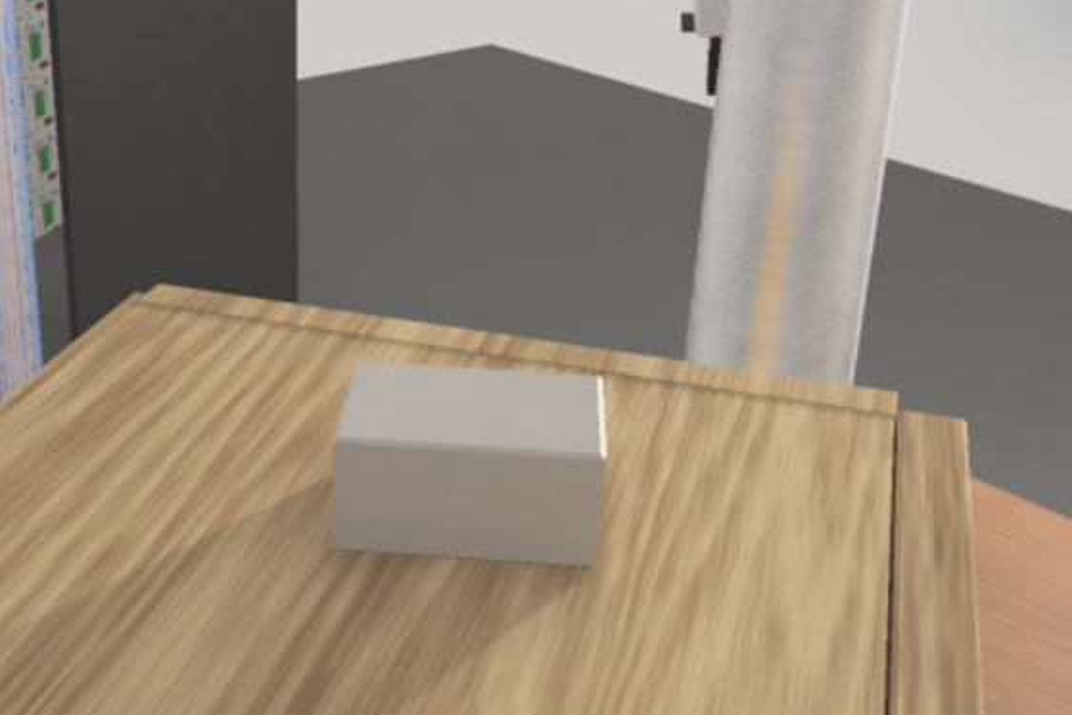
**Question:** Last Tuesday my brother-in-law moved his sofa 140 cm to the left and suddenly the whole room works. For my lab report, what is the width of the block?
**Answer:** 4.5 cm

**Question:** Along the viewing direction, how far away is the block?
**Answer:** 26 cm

